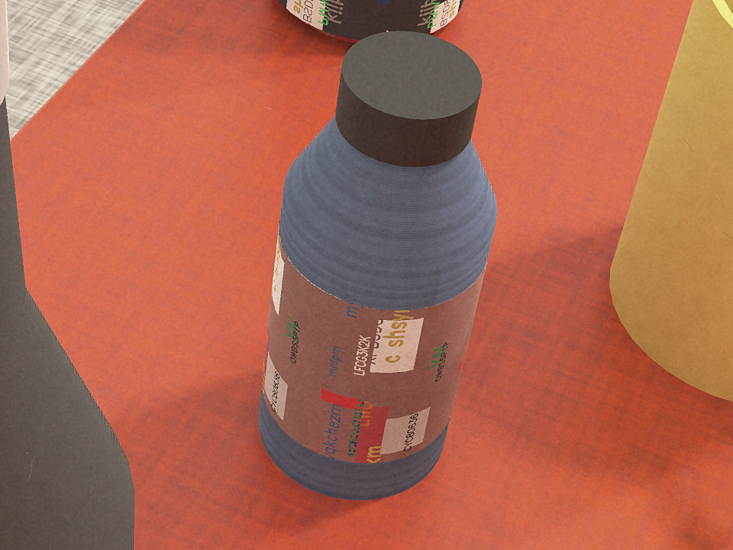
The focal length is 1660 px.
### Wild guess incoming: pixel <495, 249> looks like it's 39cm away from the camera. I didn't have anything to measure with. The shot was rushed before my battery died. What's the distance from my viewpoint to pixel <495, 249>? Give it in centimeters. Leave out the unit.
49

